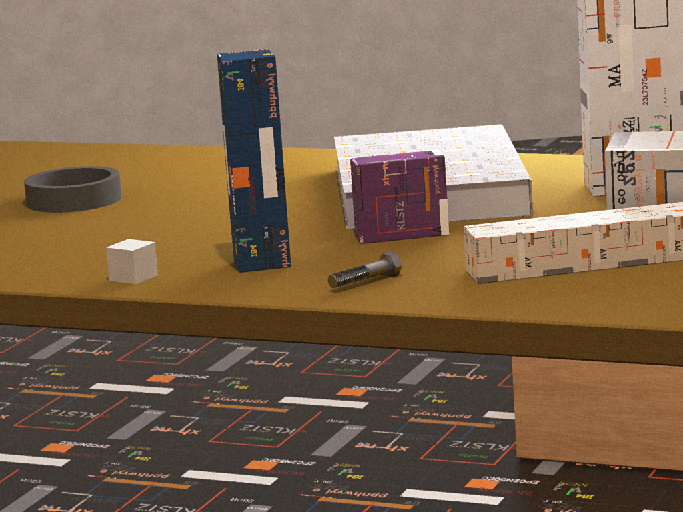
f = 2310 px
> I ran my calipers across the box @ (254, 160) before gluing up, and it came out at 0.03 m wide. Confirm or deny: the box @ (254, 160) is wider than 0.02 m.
Yes
